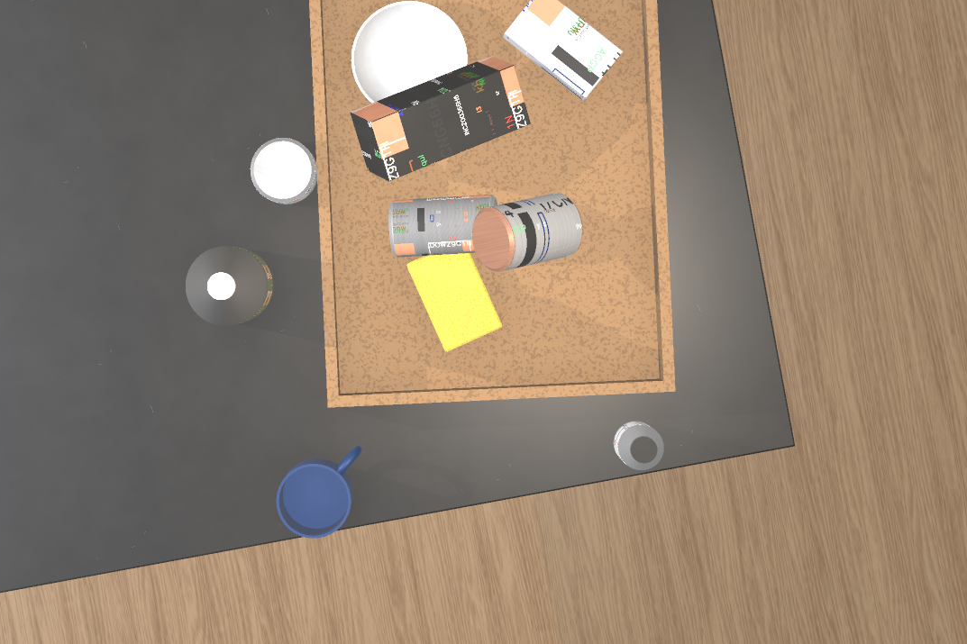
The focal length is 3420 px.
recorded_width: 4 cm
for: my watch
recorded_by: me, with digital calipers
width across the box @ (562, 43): 7 cm.
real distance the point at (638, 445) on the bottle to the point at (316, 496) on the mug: 40 cm.
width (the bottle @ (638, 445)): 5 cm.
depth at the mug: 400 cm.
